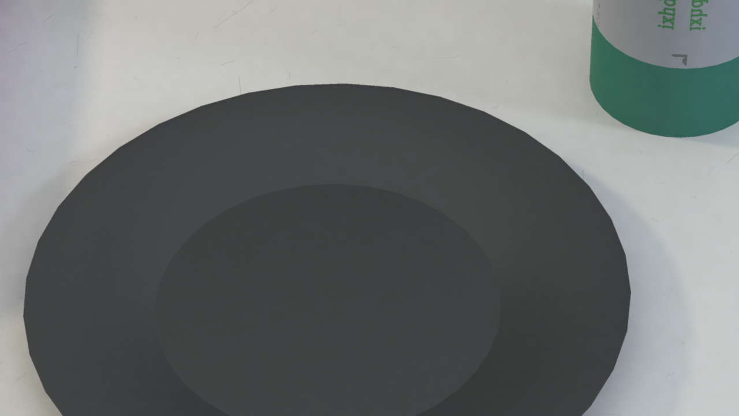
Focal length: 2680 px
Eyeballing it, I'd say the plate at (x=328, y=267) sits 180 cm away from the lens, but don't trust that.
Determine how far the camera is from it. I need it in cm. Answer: 111 cm
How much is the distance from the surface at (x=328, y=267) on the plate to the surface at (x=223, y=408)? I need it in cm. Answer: 8.7 cm
